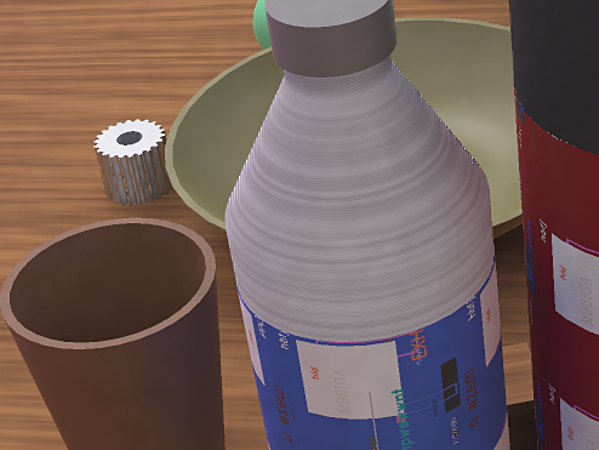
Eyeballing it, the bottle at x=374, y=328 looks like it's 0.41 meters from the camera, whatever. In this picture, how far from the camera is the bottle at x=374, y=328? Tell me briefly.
Roughly 0.406 meters from the viewpoint.
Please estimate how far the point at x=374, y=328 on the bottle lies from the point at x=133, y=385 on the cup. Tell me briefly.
Straight line: 0.108 meters.
